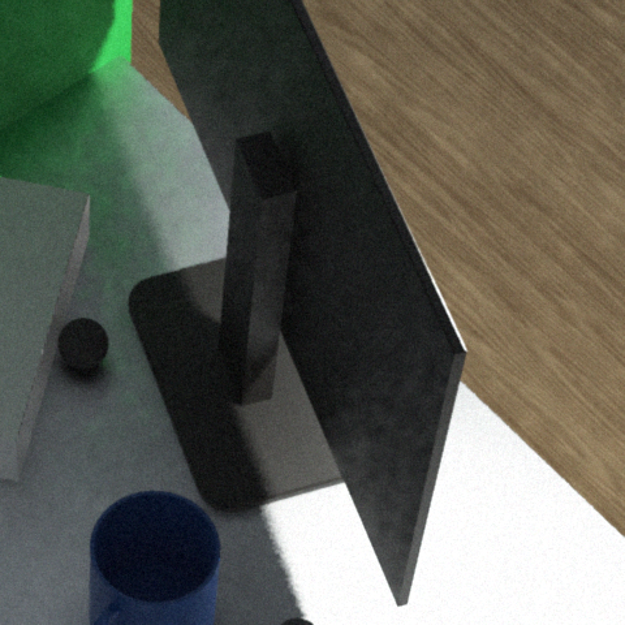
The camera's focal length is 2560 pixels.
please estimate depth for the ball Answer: 2 metres
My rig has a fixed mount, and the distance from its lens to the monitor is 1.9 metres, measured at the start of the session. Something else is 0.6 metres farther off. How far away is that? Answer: 2.5 metres
